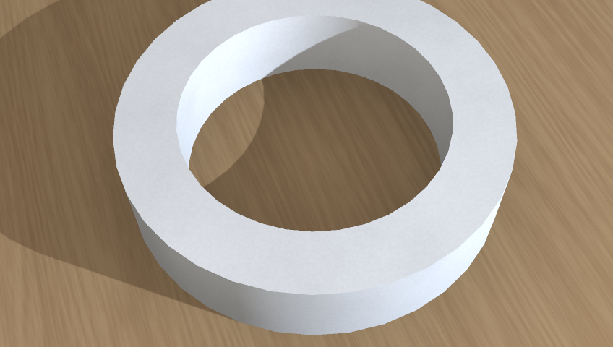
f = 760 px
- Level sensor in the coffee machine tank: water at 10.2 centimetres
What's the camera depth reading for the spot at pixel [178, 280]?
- Approx. 20.4 centimetres.
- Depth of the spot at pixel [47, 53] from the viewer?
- Approx. 25.8 centimetres.
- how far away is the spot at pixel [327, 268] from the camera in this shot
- Approx. 18.3 centimetres.
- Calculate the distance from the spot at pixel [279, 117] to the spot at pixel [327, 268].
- Approx. 7.1 centimetres.
